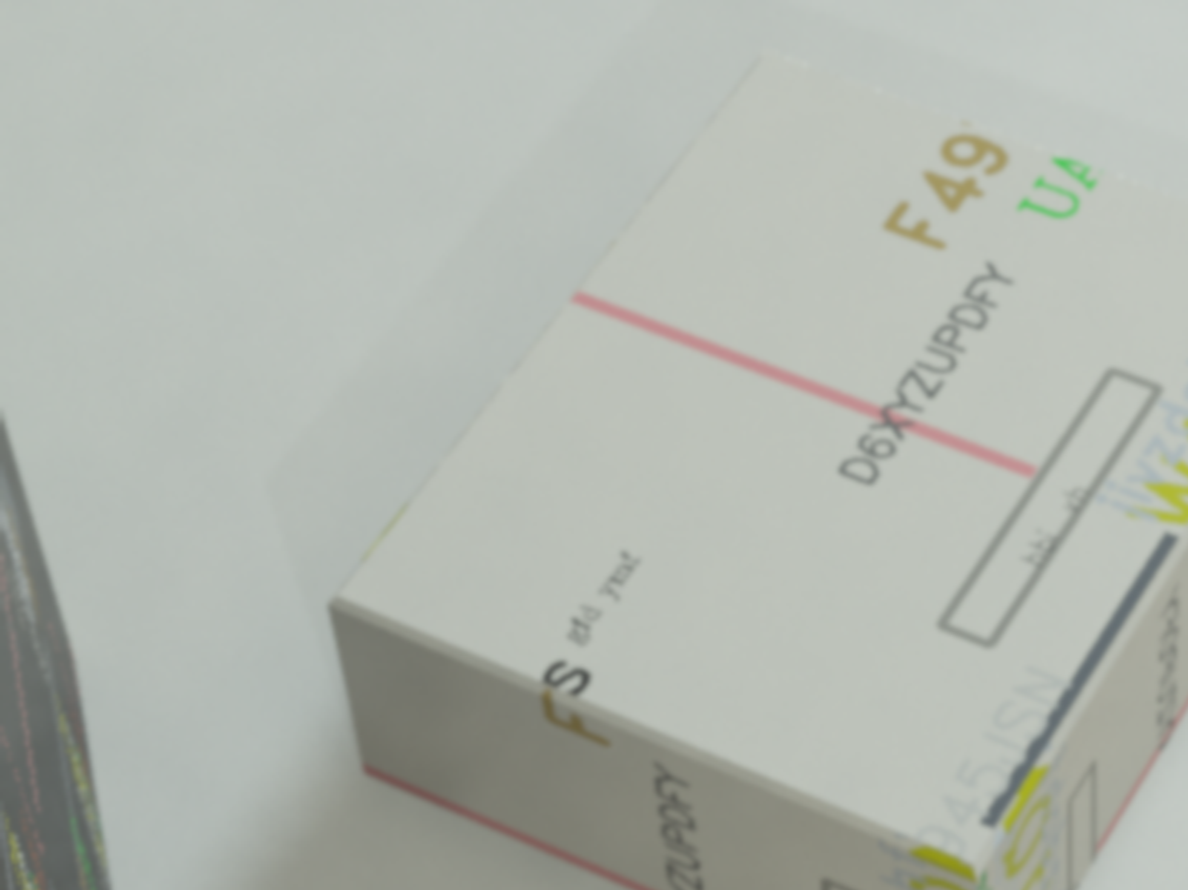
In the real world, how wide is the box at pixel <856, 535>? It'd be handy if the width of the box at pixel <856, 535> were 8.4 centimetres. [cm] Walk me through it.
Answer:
Depth ≈ 41.0 cm
Edges: (550, 325), (1183, 714)
Span in pixels = √((1183 − 550)² + (714 − 325)²) = 743 px
Focal length ≈ 4220 px
Real span = depth × span in pixels ÷ focal length = 41.0 × 743 ÷ 4220 = 7.2 cm
